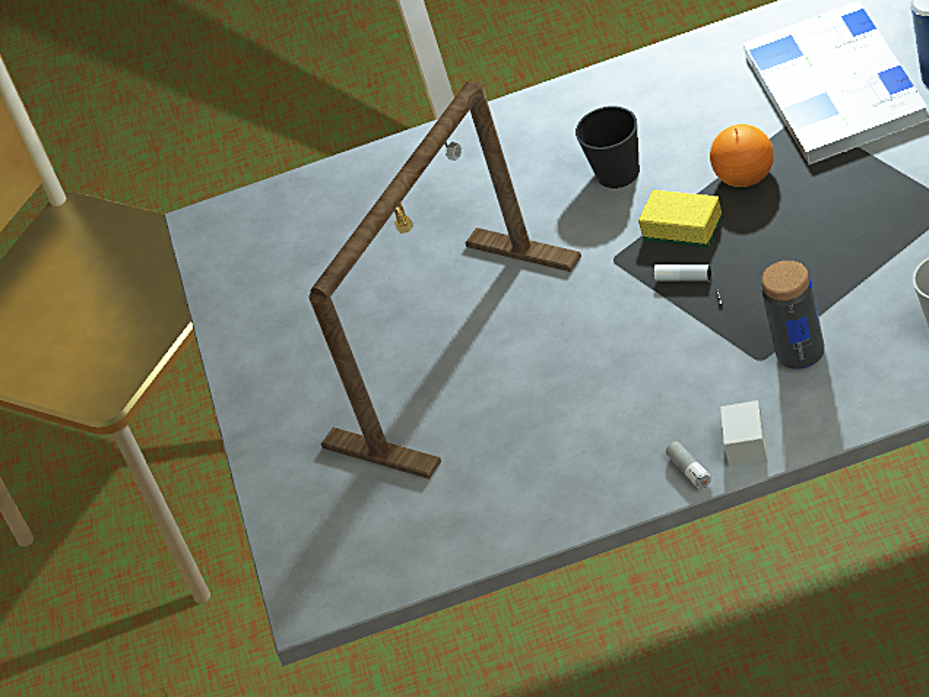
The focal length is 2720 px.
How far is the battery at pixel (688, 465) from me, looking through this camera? 3.22 m
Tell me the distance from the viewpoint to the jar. 3.24 m
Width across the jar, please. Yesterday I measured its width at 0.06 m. 0.06 m
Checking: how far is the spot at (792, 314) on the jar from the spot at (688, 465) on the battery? 0.23 m
